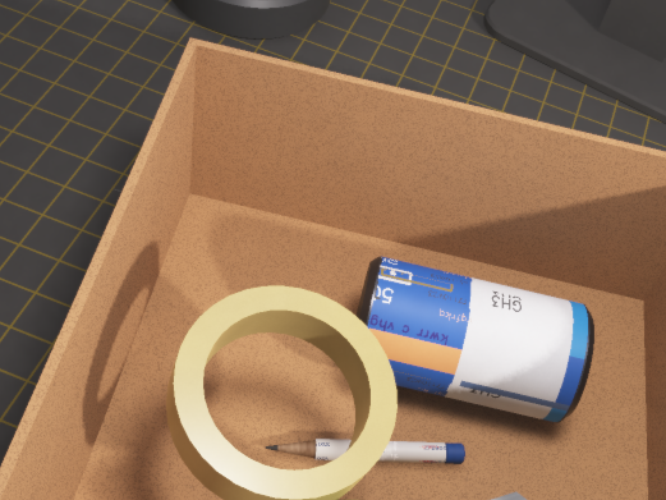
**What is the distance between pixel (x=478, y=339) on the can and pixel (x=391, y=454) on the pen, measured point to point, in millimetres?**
75

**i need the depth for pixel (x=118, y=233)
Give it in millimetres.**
447

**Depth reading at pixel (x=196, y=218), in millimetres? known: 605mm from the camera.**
605

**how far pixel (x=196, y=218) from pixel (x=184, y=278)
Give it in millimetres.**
46

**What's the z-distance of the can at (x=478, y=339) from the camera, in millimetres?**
503

